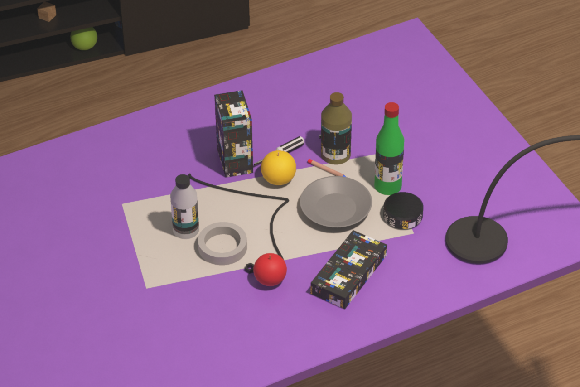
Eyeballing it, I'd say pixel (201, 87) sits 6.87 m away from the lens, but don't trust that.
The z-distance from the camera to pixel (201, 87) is 5.34 m.
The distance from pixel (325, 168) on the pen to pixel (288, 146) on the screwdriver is 0.1 m.
